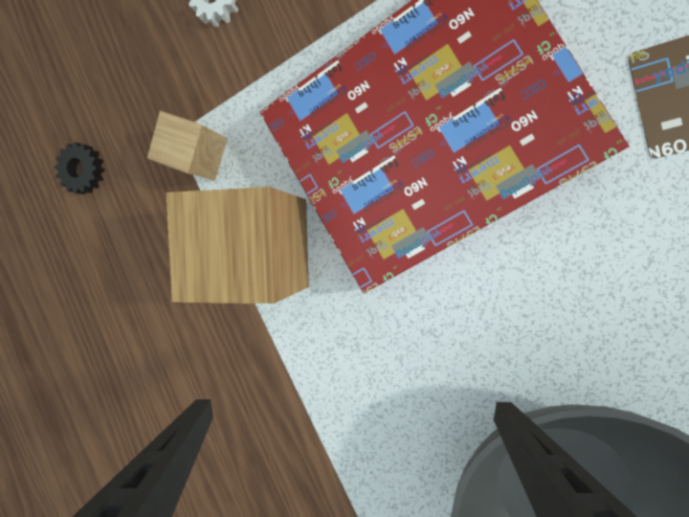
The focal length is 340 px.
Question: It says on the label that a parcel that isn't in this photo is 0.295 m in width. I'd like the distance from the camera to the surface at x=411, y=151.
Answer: 0.174 m

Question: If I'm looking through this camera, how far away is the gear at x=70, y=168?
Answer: 0.238 m

